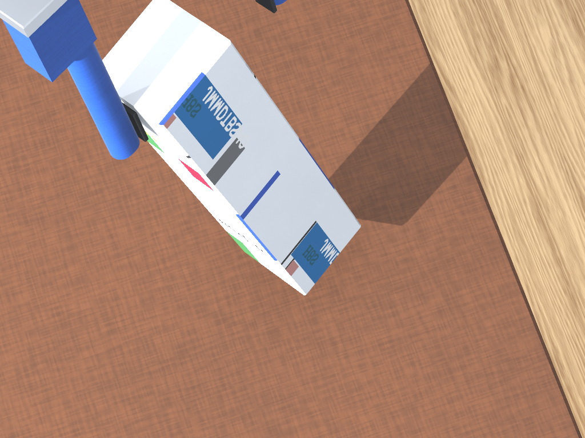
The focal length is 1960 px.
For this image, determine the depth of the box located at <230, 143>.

77.1 cm

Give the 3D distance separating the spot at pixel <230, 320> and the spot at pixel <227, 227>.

6.3 cm

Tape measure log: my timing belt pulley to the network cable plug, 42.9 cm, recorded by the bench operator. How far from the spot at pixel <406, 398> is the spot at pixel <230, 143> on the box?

18.9 cm

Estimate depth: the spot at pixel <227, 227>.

86.9 cm

